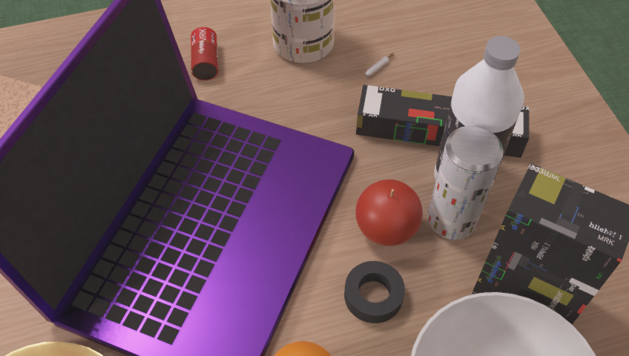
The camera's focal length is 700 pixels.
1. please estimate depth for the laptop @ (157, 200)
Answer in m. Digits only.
0.753
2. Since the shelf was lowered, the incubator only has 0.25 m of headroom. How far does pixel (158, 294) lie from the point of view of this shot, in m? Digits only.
0.693
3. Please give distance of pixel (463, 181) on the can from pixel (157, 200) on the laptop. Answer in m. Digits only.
0.326
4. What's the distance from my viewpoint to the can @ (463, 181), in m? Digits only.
0.649
